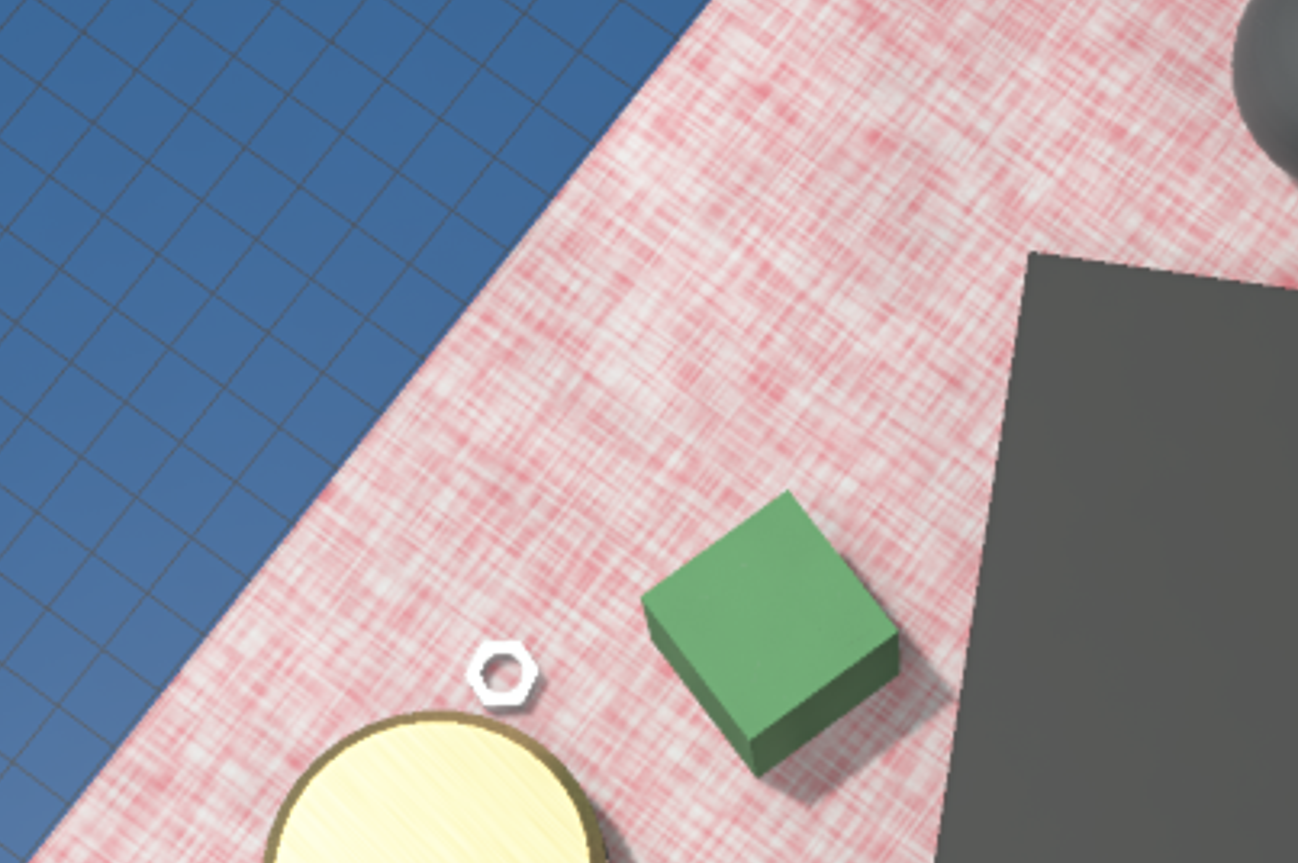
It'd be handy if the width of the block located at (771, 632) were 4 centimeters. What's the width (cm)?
5 centimeters
